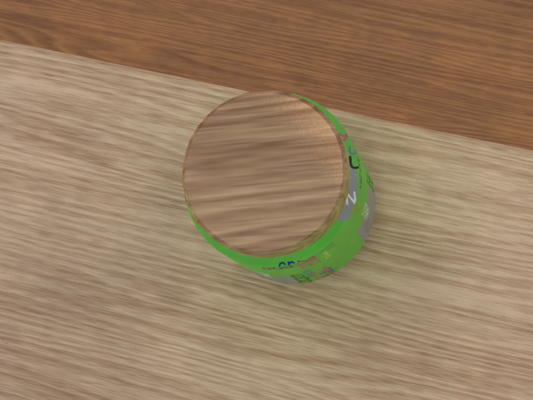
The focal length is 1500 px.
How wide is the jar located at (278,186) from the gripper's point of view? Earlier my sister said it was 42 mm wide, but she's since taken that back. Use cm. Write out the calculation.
Depth ≈ 72.3 cm
Edges: (201, 233), (353, 144)
Apparent span = √((353 - 201)² + (233 - 144)²) = 176 px
True span = depth · apparent span / focal length = 72.3 · 176 / 1500 = 8.5 cm
